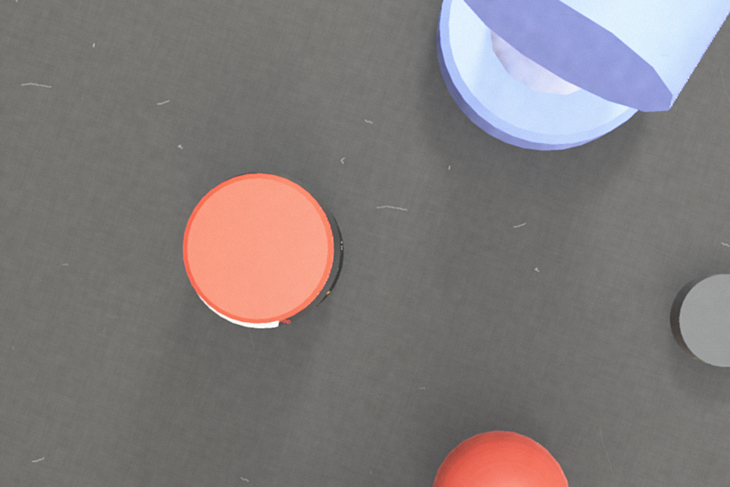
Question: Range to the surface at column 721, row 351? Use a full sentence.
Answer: The z-distance from the camera to the surface at column 721, row 351 is 53.1 cm.

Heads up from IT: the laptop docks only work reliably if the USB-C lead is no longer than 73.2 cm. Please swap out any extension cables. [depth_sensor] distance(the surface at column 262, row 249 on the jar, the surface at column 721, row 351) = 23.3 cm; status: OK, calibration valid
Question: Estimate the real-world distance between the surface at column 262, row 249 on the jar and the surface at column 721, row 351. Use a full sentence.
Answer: The direct distance between the surface at column 262, row 249 on the jar and the surface at column 721, row 351 works out to 23.3 cm.

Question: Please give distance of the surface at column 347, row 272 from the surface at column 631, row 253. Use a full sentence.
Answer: Measured in 3D, the distance from the surface at column 347, row 272 to the surface at column 631, row 253 is 14.1 cm.

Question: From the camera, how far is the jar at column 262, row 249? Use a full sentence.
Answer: The distance from the camera to the jar at column 262, row 249 is 44.8 cm.

